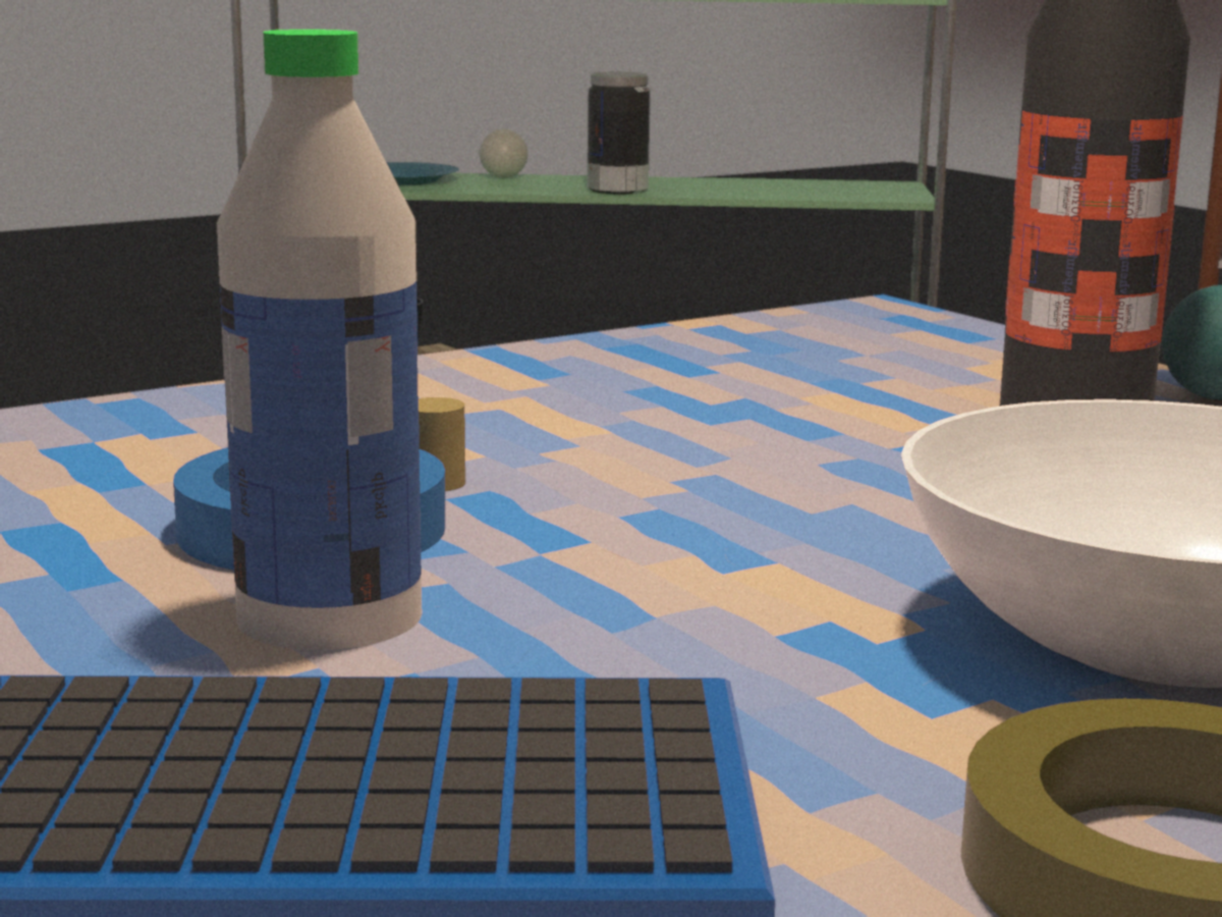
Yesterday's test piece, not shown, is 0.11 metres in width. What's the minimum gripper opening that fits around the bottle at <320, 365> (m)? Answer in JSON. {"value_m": 0.063}
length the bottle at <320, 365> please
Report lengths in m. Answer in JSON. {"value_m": 0.201}
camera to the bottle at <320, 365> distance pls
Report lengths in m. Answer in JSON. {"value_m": 0.578}
